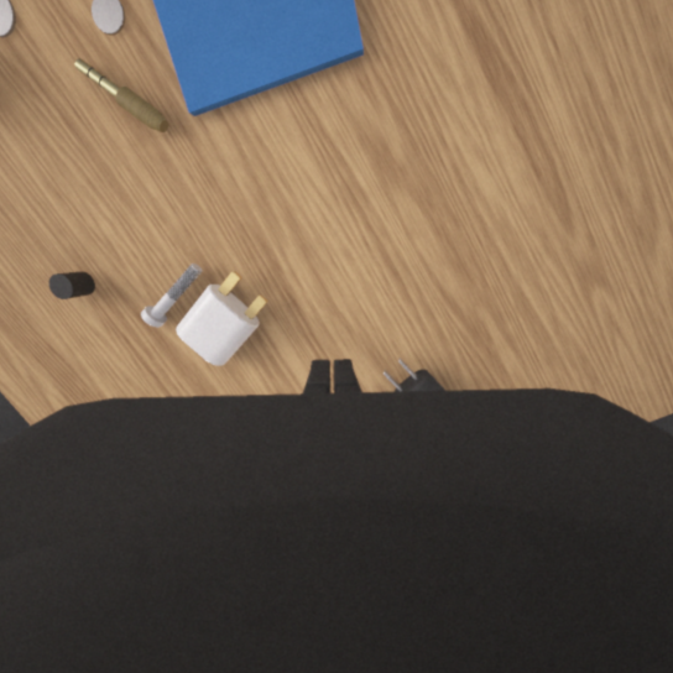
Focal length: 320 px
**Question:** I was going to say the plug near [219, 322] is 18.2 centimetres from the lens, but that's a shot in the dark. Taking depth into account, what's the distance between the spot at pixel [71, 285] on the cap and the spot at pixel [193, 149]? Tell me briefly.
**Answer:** ~11.9 centimetres

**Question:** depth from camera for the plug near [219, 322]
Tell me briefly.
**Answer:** The camera is 20.3 centimetres from the plug near [219, 322].

